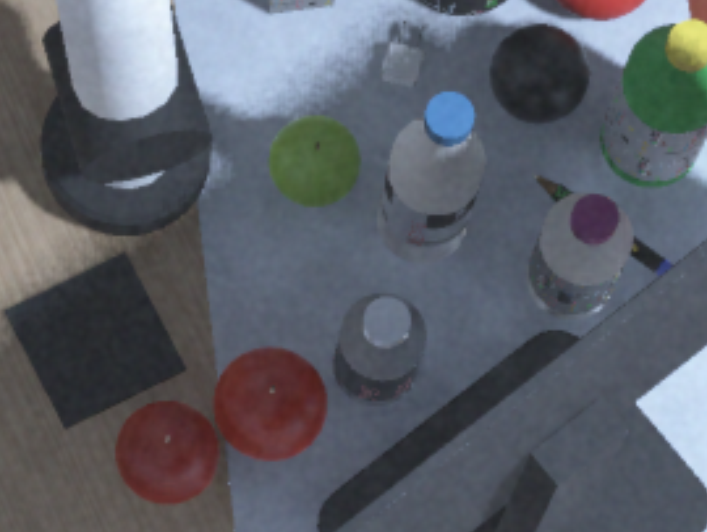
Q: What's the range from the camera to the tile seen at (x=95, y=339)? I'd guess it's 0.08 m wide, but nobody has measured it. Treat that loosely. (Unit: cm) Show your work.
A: True size ~ 9.0 cm
Endpoints: (34, 371), (156, 310)
Size in the image = sqrt((156 - 34)**2 + (371 - 310)**2) = 136 px
Focal length ~ 4030 px
Distance = focal length * true size / size in the image = 4030 * 9.0 / 136 = 266.7 cm
